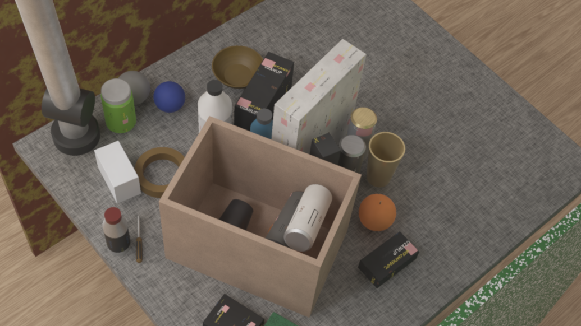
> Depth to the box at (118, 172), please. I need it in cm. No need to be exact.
About 173 cm
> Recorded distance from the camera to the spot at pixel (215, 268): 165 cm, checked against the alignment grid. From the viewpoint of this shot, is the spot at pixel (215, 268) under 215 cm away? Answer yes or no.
Yes
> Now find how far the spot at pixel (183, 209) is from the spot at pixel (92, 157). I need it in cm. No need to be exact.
About 39 cm
